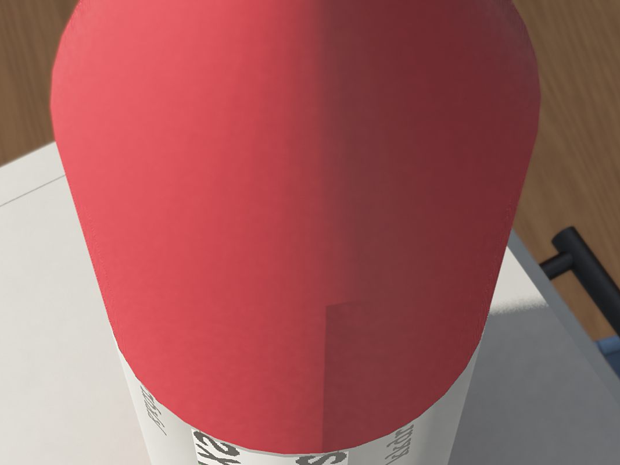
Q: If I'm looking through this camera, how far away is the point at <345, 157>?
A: 23 centimetres.
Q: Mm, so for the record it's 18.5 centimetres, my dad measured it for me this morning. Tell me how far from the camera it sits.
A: 18.5 centimetres.
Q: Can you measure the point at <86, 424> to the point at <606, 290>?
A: 16.4 centimetres.
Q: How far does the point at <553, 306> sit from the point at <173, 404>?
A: 18.8 centimetres.
